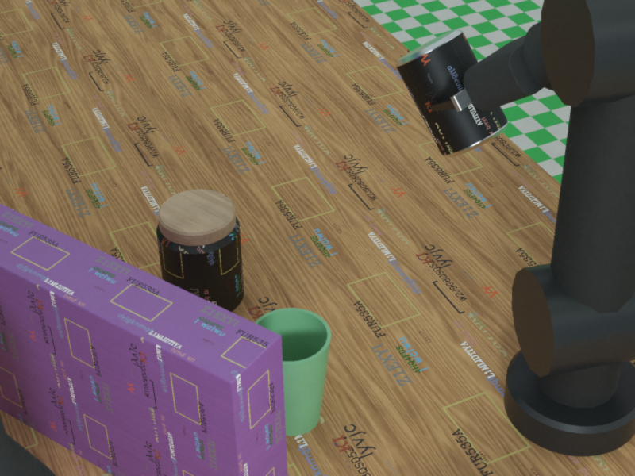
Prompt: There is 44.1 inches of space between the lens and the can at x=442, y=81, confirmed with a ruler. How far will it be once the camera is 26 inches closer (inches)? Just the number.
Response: 18.1

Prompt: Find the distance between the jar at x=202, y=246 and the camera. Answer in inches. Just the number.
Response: 40.1

